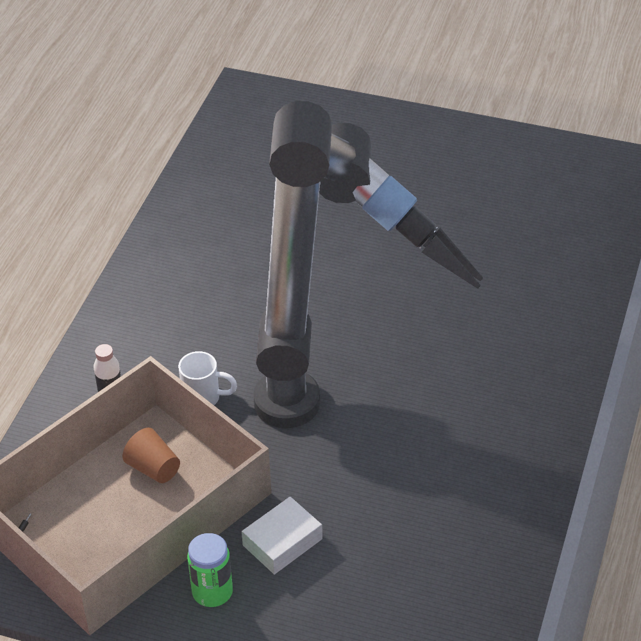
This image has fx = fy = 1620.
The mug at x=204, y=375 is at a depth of 10 feet.
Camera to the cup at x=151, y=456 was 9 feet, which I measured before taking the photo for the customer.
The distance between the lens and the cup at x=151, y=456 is 9 feet.
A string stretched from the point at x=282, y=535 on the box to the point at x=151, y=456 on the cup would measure 1 foot.
